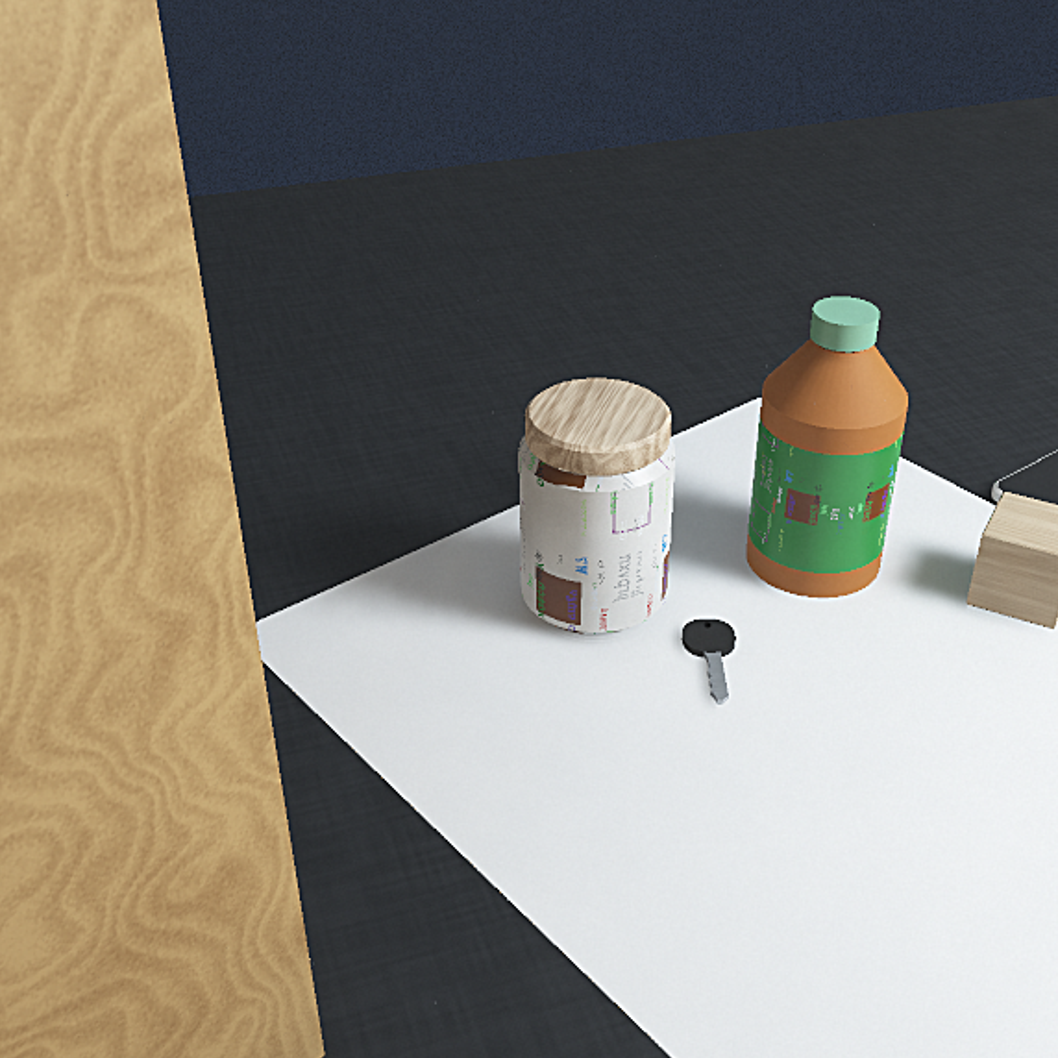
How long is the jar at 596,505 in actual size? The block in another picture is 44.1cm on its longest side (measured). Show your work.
Depth ≈ 64.4 cm
Edge pixels: (597, 380), (597, 633)
Apparent span = 633 − 380 = 253 px
Focal length ≈ 1400 px
Real span = depth × apparent span ÷ focal length = 64.4 × 253 ÷ 1400 = 11.6 cm
